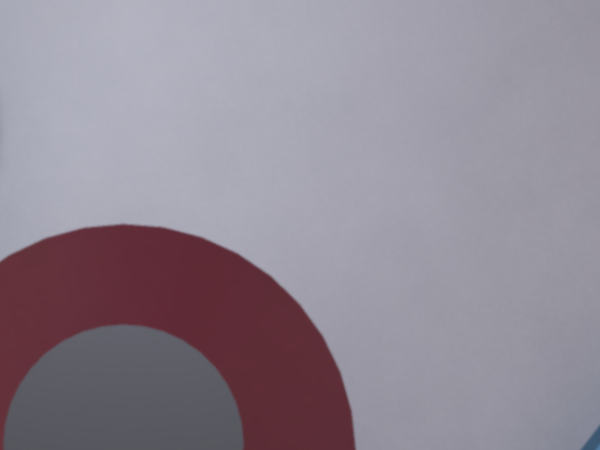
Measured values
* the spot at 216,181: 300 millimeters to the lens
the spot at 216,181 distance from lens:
300 millimeters.
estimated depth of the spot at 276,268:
299 millimeters.
